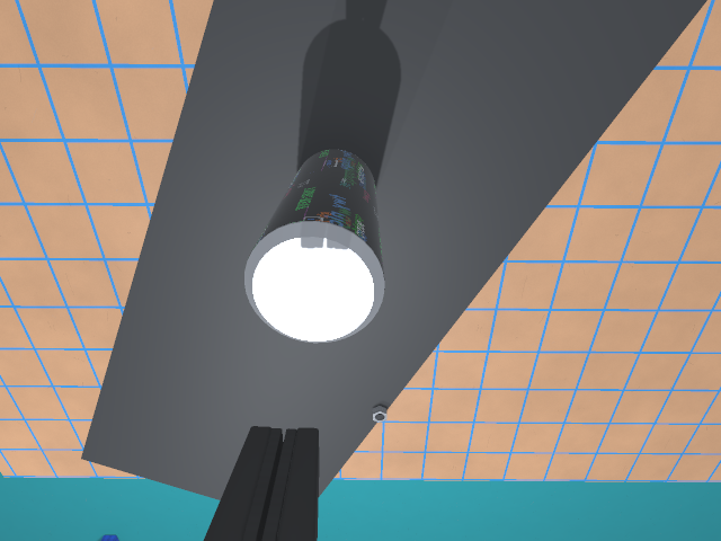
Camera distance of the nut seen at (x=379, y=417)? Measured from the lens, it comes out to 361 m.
It looks closer to 361 mm, so I'd double-check that 361 m.
